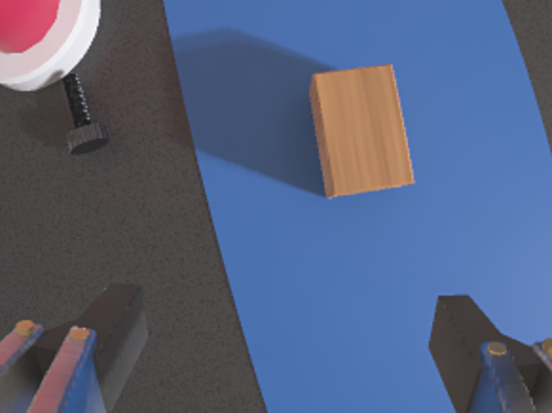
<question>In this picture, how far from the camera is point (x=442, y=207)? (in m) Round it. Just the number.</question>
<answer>0.24</answer>
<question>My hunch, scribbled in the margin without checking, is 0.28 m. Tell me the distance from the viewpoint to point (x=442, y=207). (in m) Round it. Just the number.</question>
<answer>0.24</answer>
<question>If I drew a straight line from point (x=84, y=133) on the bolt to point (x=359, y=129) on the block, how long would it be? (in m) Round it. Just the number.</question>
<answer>0.14</answer>
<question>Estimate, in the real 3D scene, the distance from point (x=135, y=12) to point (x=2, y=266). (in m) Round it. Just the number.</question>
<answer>0.18</answer>
